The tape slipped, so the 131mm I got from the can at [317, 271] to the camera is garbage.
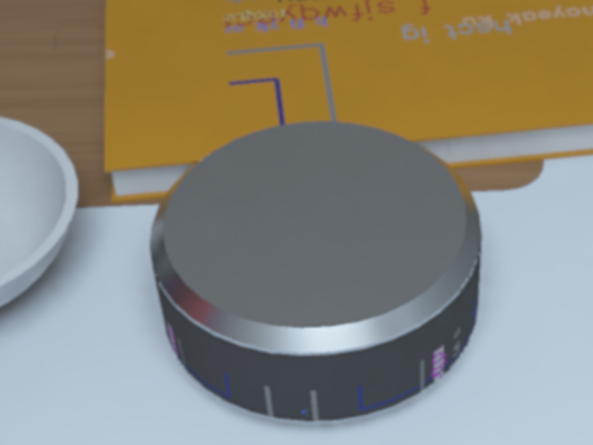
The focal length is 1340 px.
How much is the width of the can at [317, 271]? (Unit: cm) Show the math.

Distance from the camera ≈ 33.3 cm
Endpoints: (154, 272), (479, 272)
Size in pixels = 479 − 154 = 325 px
Real size = distance from the camera × size in pixels / focal length = 33.3 × 325 / 1340 = 8.1 cm
